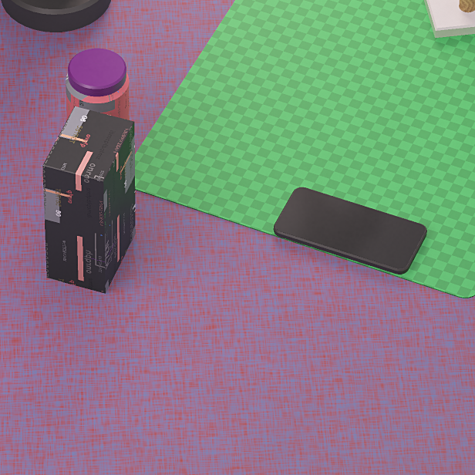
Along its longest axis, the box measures 0.19 m.
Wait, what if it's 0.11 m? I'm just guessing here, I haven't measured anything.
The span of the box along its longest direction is 0.19 m.
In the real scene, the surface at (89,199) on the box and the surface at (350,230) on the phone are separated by 0.31 m, point to point.
